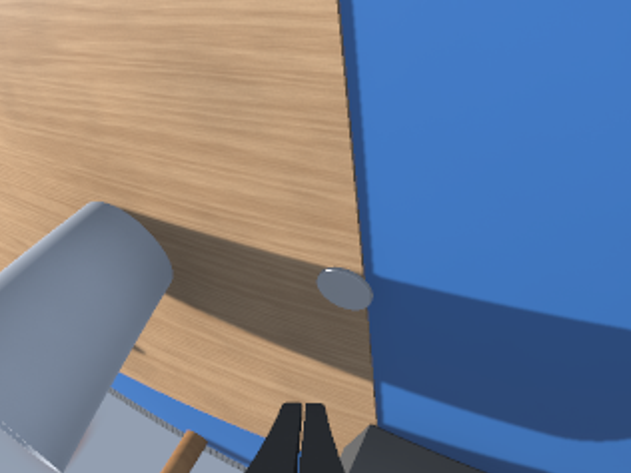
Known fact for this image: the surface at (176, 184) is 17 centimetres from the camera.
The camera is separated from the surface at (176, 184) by 17 centimetres.
